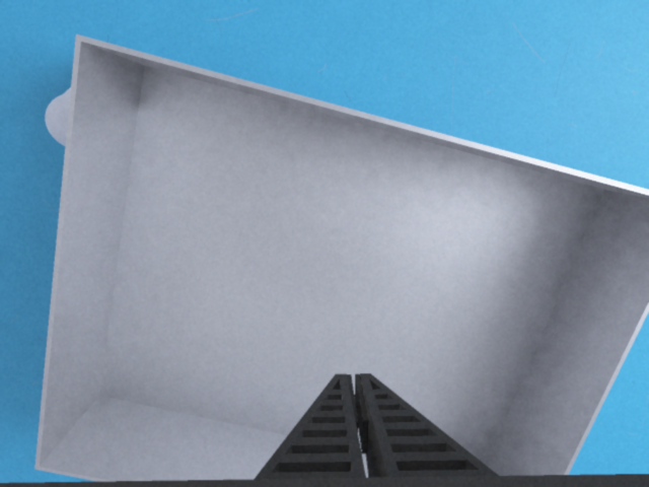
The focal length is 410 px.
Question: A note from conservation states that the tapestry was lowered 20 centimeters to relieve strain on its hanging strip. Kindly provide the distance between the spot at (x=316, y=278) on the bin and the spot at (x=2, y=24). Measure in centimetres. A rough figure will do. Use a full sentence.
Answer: The 3D distance between the spot at (x=316, y=278) on the bin and the spot at (x=2, y=24) comes to 22 centimeters.

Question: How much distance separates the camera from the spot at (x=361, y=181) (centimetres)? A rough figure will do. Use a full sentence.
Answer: The spot at (x=361, y=181) sits 24 centimeters from the camera.

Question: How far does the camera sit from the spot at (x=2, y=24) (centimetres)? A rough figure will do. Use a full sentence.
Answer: The depth of the spot at (x=2, y=24) is 22 centimeters.

